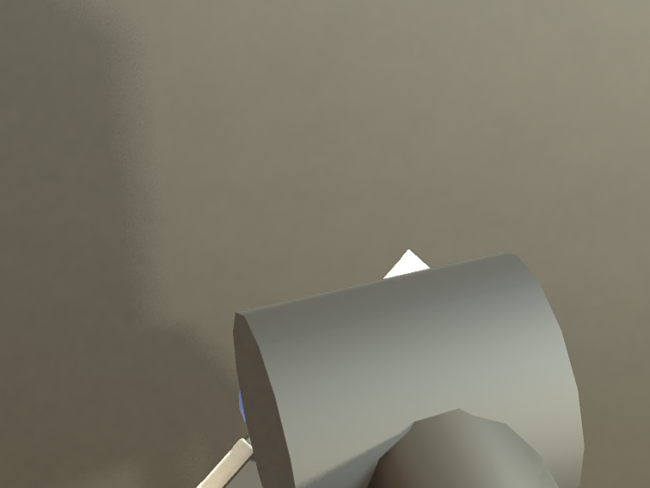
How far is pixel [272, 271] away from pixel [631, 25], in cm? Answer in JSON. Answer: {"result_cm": 34.2}
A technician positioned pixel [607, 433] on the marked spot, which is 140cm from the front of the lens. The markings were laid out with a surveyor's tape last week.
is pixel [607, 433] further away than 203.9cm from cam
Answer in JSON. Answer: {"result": false}
